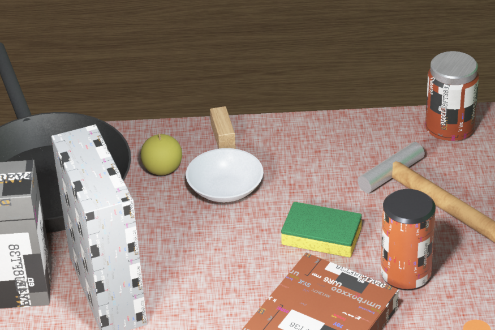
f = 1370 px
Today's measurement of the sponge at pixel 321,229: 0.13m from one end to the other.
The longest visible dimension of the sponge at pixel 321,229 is 0.13m.
